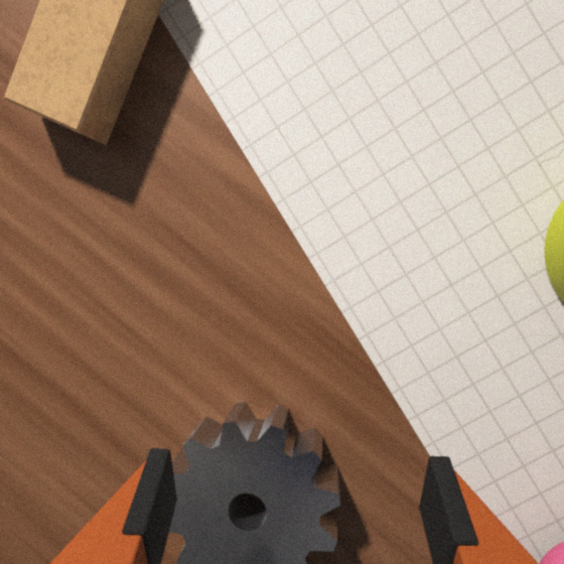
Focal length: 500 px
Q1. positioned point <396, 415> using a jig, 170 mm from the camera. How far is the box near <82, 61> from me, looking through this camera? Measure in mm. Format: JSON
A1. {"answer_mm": 151}

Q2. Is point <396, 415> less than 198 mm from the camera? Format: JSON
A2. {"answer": true}

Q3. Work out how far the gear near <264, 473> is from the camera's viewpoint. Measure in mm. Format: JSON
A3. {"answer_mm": 155}

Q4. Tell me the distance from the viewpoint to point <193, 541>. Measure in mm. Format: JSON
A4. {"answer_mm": 159}

